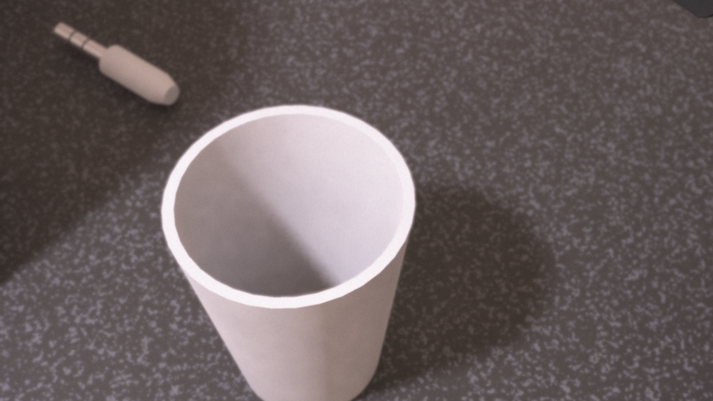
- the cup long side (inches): 3
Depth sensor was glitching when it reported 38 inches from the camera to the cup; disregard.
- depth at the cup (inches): 12
